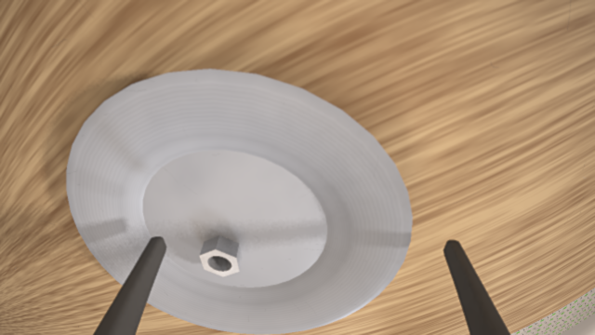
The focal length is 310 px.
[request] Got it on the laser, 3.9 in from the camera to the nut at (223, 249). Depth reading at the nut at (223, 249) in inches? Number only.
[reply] 3.9
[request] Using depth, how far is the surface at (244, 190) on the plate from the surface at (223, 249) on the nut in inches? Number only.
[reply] 0.9
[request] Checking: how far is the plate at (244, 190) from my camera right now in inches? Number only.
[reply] 3.6
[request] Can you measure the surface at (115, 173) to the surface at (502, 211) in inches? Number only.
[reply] 5.4
